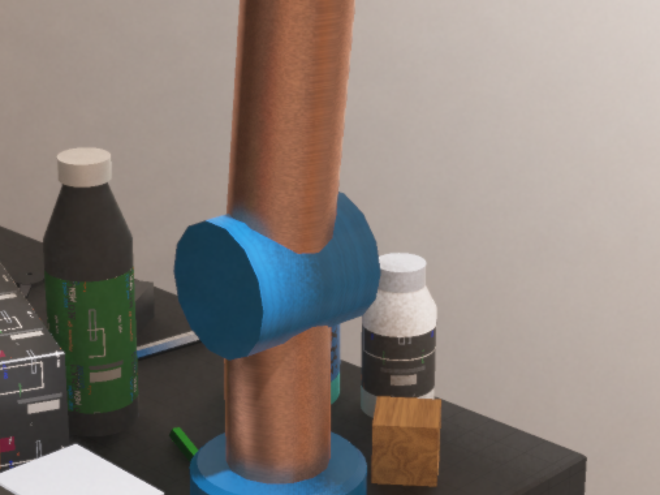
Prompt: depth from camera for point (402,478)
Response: Around 106.4 centimeters.

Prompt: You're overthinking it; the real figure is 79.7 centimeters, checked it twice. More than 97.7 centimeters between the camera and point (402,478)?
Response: Nope.

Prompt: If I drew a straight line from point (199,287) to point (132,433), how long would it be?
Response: Around 14 centimeters.

